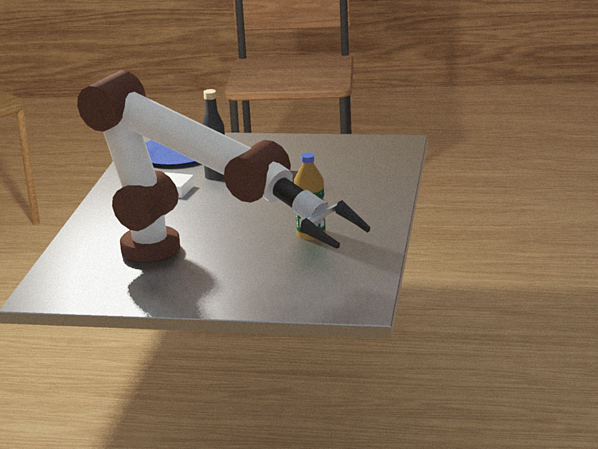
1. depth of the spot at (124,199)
~2.84 metres
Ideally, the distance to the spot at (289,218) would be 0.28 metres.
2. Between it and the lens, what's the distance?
~3.06 metres
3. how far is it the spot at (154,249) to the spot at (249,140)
~0.76 metres
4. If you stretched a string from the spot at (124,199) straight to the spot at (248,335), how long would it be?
~1.04 metres
